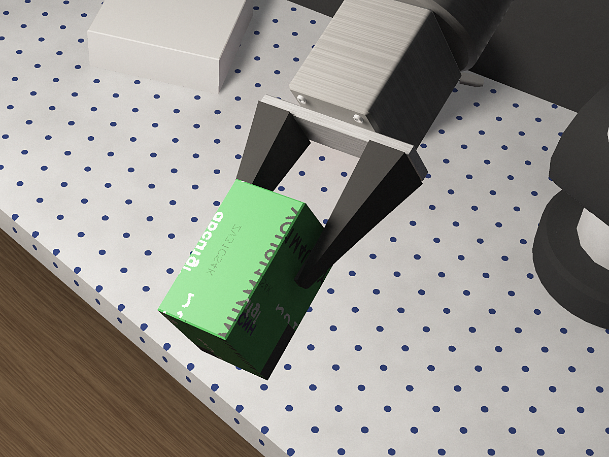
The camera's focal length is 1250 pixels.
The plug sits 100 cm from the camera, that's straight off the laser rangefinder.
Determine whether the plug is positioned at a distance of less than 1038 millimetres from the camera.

yep

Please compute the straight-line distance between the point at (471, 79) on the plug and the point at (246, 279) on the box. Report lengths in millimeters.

~526 millimetres

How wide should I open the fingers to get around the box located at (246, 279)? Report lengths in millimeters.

~57 millimetres

